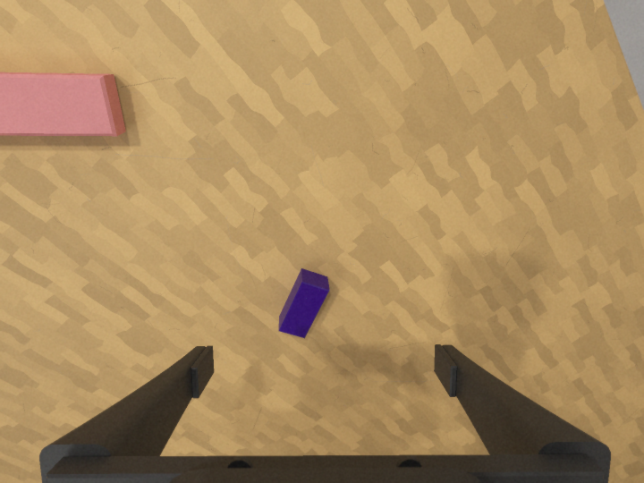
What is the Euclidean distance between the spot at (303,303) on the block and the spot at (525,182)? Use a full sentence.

The spot at (303,303) on the block and the spot at (525,182) are 6.1 inches apart.

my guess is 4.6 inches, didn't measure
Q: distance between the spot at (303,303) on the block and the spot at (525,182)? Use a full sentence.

The distance from the spot at (303,303) on the block to the spot at (525,182) is 6.1 inches.

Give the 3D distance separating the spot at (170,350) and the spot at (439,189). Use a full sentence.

Measured point to point, the spot at (170,350) and the spot at (439,189) are 8.3 inches apart.

